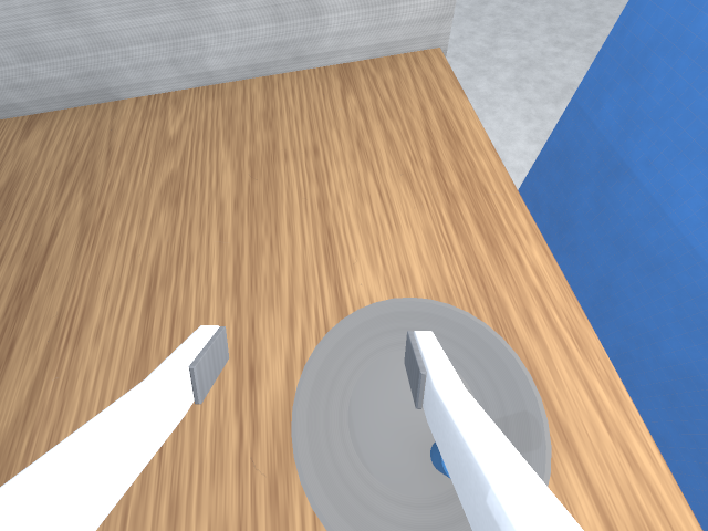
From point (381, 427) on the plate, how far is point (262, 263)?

Just about 174 mm.

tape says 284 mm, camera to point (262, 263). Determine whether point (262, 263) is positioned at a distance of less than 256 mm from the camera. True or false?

false

